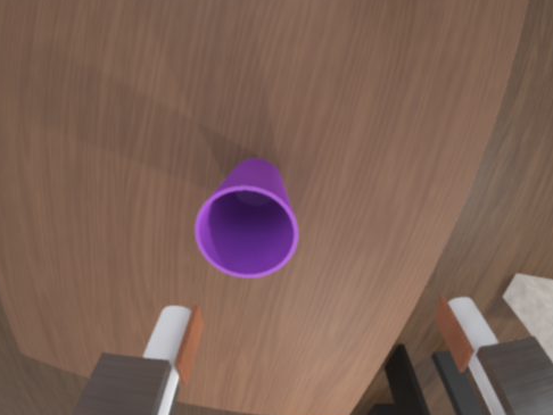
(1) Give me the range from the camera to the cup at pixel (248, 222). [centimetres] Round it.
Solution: approximately 33 cm
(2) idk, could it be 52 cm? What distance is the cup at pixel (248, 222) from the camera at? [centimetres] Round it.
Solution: approximately 33 cm
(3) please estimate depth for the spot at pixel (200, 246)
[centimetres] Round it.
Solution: approximately 25 cm
